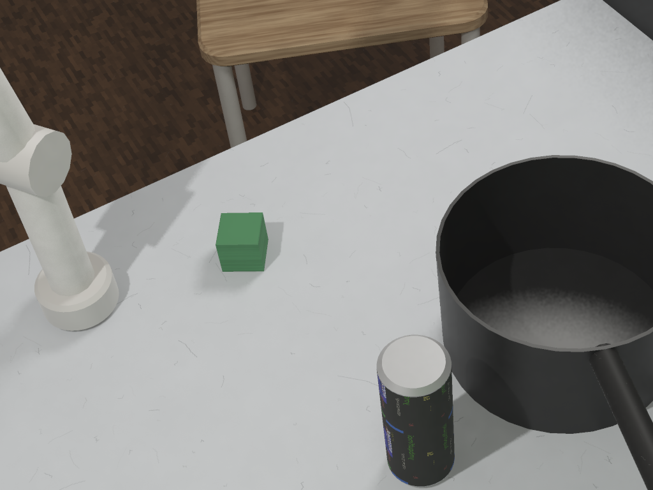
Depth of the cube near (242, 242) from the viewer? 104.6 centimeters
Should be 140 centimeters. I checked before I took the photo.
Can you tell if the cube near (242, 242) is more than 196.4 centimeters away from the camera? No
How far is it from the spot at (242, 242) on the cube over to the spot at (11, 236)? 165.5 centimeters
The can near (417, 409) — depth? 110.4 centimeters
